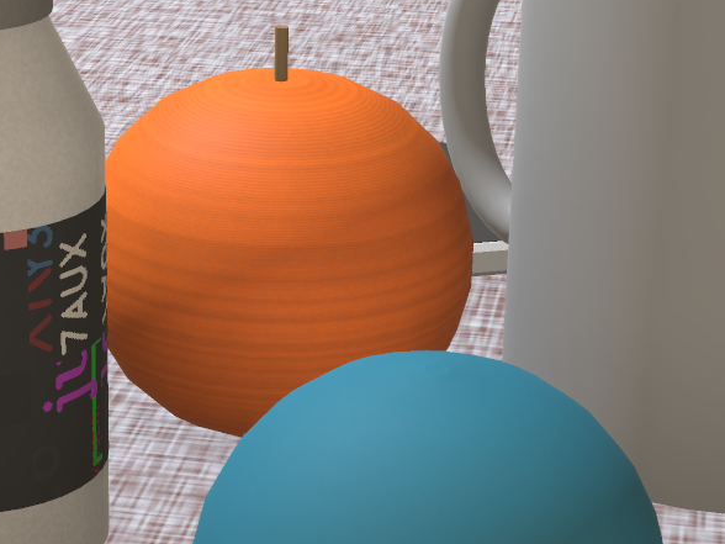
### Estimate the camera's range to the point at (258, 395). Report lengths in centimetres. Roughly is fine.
41 centimeters

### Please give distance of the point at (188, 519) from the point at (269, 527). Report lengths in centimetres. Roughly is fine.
12 centimeters

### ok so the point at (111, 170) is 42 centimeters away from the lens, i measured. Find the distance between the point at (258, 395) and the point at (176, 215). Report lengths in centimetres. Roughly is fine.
4 centimeters

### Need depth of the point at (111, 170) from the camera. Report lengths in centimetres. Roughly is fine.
42 centimeters

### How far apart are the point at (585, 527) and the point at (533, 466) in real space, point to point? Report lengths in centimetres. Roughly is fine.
1 centimeter

